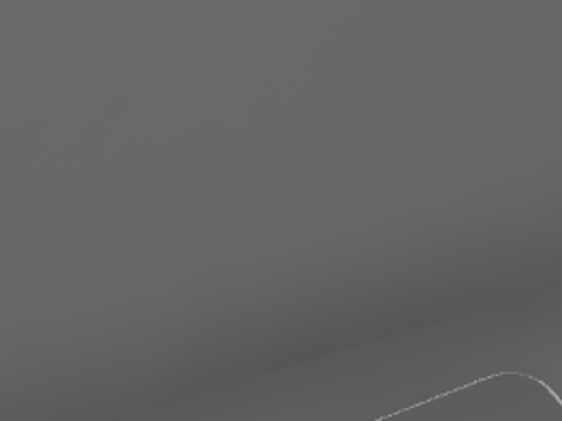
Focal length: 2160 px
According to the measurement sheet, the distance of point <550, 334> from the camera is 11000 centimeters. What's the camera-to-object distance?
That 11000 centimeters doesn't fit this picture. I'd estimate 50.6 centimeters.
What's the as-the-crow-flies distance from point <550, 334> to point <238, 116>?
About 10.3 centimeters.
